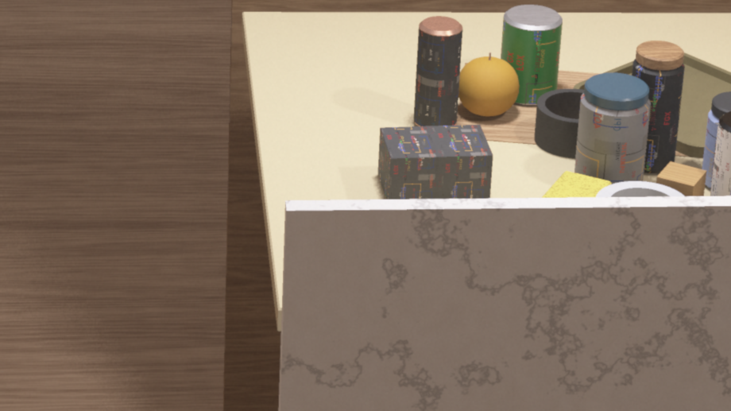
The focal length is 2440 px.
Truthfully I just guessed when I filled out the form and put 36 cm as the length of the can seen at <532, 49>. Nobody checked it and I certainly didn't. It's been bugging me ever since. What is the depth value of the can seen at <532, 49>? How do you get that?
Actual span ≈ 12.7 cm
Opposite edges: (526, 106), (534, 4)
Span in pixels = √((534 − 526)² + (106 − 4)²) = 102 px
Depth = focal length × actual span / span in pixels = 2440 × 12.7 / 102 = 303.8 cm
